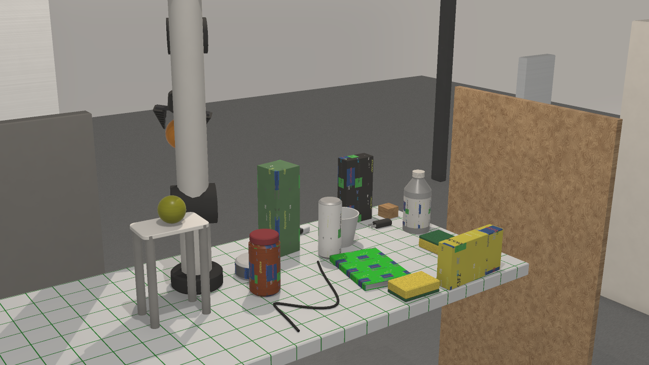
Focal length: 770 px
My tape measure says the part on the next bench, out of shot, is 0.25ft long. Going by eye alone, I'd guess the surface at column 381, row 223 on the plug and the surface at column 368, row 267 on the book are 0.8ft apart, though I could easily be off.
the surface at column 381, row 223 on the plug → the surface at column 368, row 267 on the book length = 0.9ft
